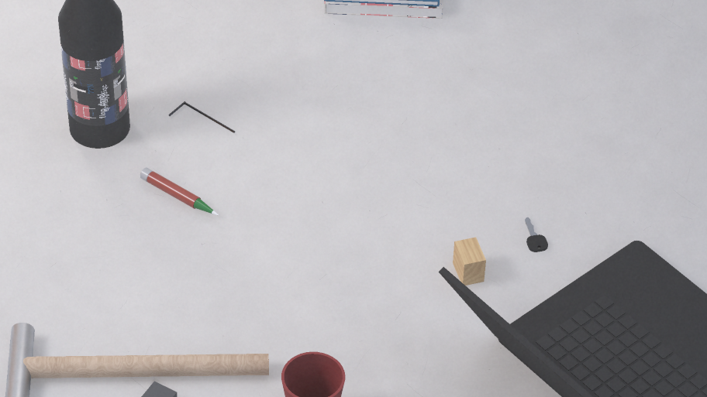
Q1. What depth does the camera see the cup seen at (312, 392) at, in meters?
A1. The range from the camera to the cup seen at (312, 392) is 2.5 m.

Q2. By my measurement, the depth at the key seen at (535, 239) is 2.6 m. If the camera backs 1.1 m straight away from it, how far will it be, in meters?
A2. That comes to 3.7 m.

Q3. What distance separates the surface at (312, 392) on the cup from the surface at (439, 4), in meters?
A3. The segment joining the surface at (312, 392) on the cup and the surface at (439, 4) has a length of 0.6 m.

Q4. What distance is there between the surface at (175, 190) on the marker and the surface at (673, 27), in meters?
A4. As the crow flies, the surface at (175, 190) on the marker to the surface at (673, 27) is 0.7 m.

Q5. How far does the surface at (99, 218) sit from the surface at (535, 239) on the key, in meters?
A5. The 3D distance between the surface at (535, 239) on the key and the surface at (99, 218) comes to 0.5 m.

